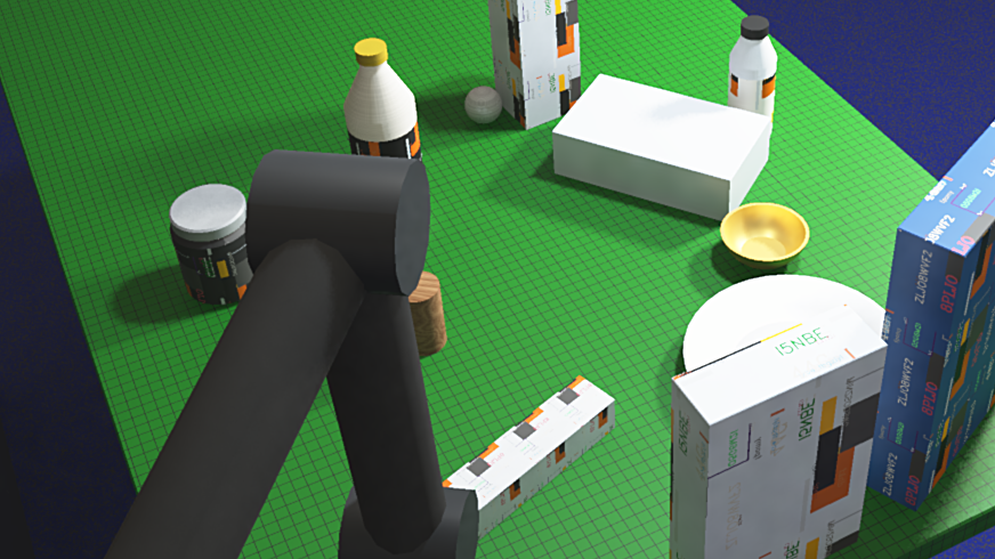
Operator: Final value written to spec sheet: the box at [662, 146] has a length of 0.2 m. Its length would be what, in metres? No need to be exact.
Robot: 0.2
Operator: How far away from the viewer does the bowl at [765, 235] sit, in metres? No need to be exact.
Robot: 1.3
